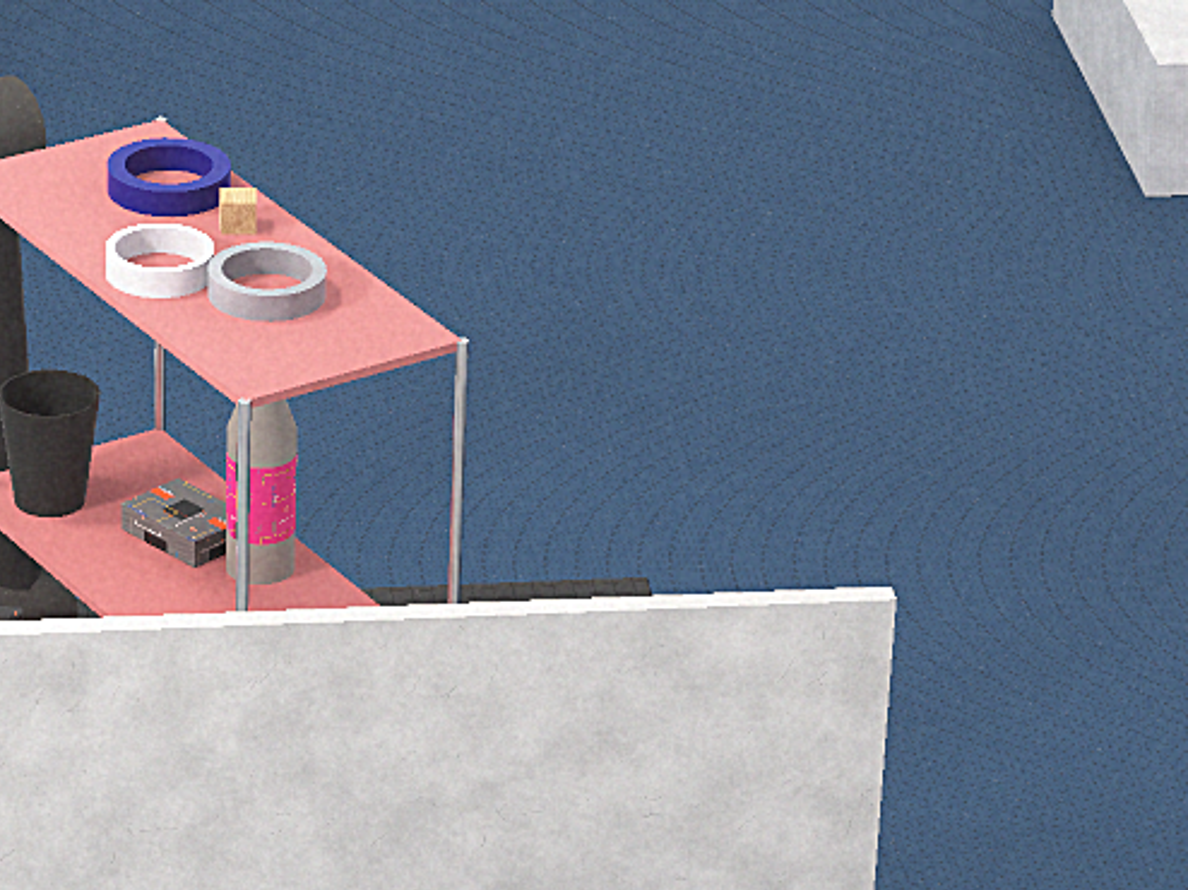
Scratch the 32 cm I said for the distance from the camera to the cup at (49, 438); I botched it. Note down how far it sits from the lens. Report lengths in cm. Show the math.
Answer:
Physical size ≈ 7.6 cm
Opposite edges: (6, 443), (92, 443)
Size in pixels = 92 - 6 = 86 px
Focal length ≈ 5880 px
Distance = focal length · physical size / size in pixels = 5880 · 7.6 / 86 = 519.6 cm
